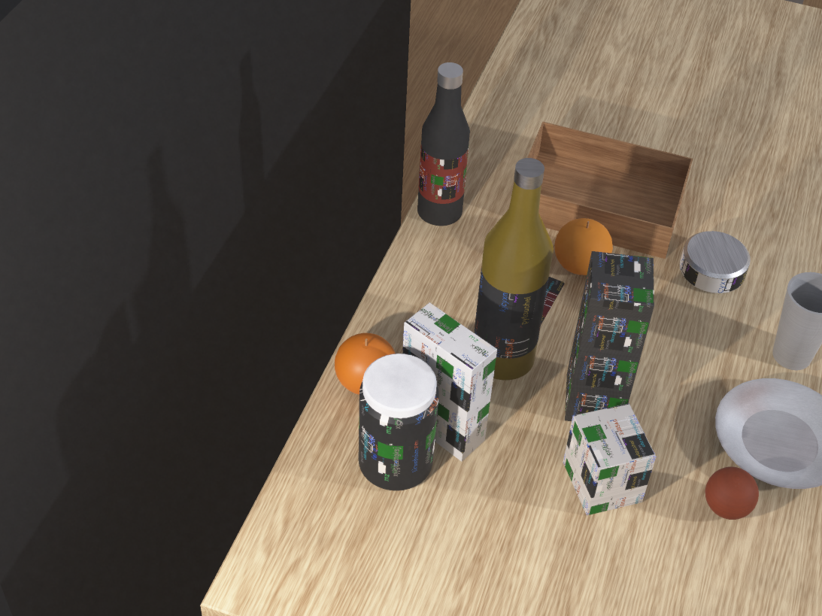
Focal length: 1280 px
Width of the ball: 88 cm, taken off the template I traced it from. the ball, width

Roughly 6 cm. The 88 cm figure must have the wrong number or unit.

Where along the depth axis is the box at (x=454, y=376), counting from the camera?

134 cm

